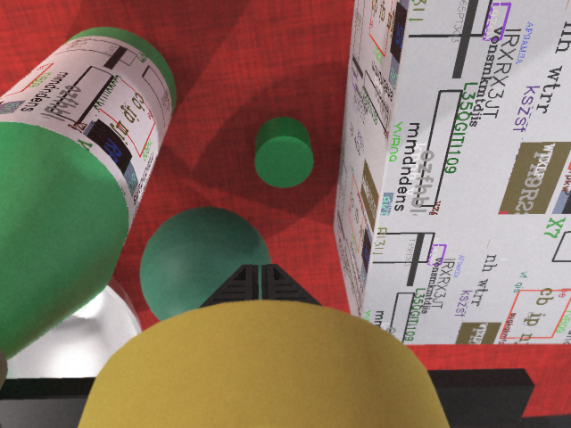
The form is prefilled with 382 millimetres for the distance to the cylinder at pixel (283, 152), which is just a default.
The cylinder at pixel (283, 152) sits 222 millimetres from the camera.
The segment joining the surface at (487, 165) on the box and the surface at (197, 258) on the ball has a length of 123 millimetres.
